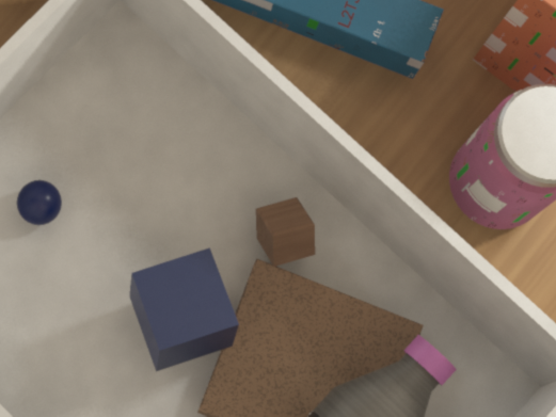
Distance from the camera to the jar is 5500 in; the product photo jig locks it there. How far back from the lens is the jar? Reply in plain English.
About 41.2 in, going by the photo. Is 5500 in a typo?
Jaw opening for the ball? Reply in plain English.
That'd be about 1.1 in.
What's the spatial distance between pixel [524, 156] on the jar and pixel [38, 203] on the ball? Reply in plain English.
It comes to 12 in.
